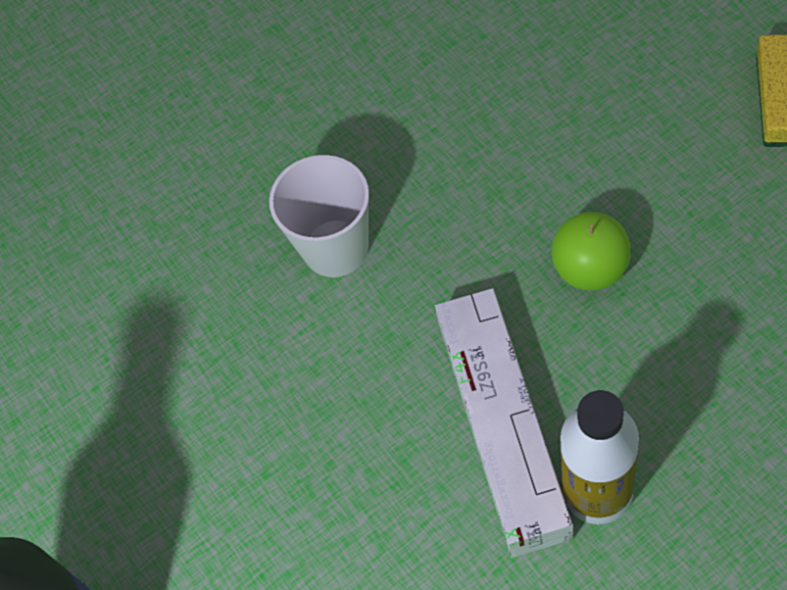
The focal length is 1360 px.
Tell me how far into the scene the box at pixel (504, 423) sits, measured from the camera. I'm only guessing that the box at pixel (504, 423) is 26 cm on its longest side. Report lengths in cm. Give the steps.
True size ≈ 20.5 cm
Edges: (465, 296), (543, 547)
Size in the image = √((543 - 465)² + (547 - 296)²) = 263 px
Depth = focal length × true size / size in the image = 1360 × 20.5 / 263 = 106.0 cm
